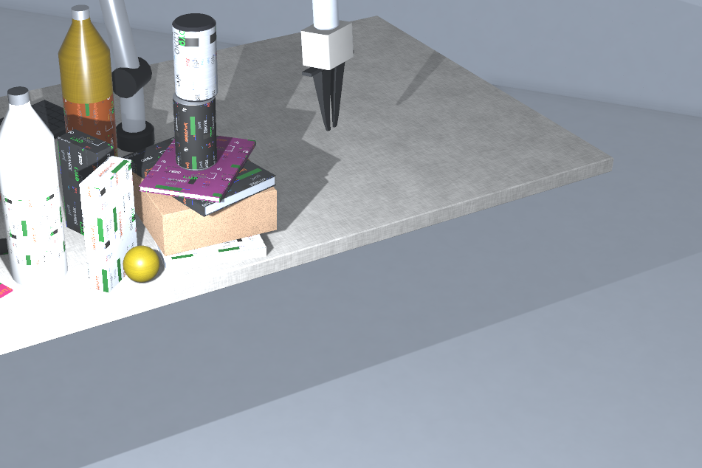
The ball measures 0.05 m across.
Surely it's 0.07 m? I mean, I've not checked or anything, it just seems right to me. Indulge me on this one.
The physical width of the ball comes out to 0.05 m.
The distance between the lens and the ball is 1.77 m.
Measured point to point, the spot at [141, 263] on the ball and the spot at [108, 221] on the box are 0.09 m apart.
